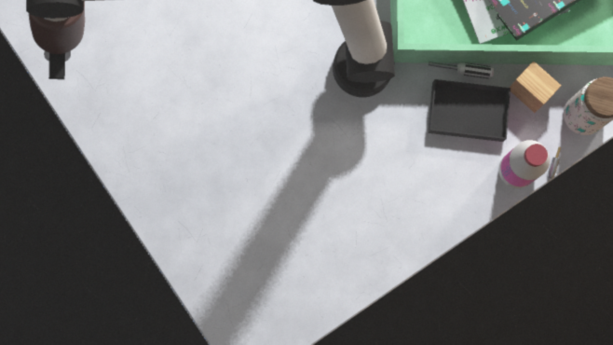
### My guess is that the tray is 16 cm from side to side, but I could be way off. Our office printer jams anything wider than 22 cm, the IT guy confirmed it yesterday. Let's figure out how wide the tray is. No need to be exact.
about 8 cm

